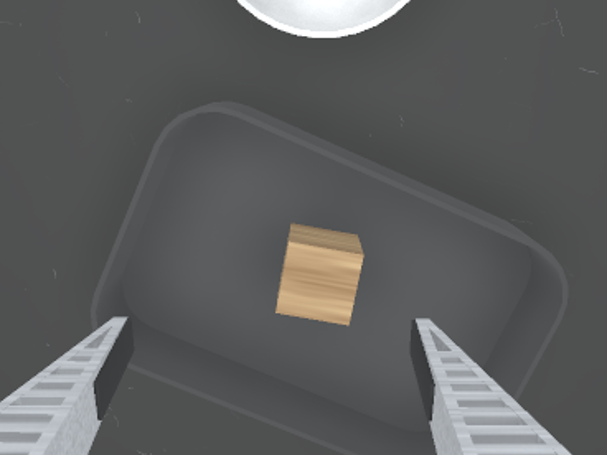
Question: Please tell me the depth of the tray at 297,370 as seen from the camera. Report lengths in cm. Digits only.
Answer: 38

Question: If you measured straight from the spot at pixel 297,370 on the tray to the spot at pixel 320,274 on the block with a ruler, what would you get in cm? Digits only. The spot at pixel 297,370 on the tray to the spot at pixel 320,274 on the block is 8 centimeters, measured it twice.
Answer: 8

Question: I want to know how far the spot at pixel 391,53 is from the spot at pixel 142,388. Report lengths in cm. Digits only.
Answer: 24

